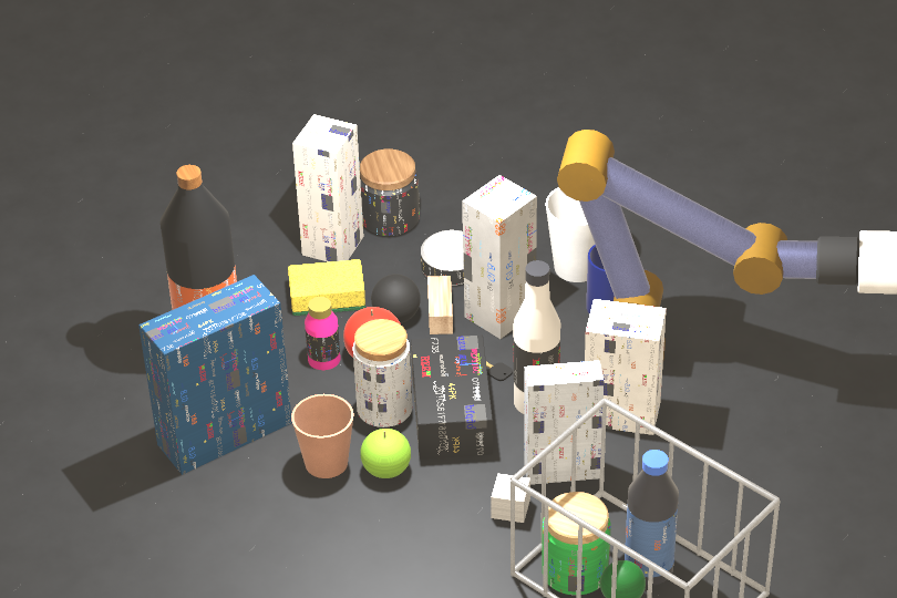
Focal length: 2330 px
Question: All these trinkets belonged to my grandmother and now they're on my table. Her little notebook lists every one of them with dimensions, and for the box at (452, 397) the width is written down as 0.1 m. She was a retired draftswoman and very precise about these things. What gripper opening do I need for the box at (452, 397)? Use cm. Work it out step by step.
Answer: Physical span ≈ 10.0 cm (from the question)
Answer: 10.0 cm
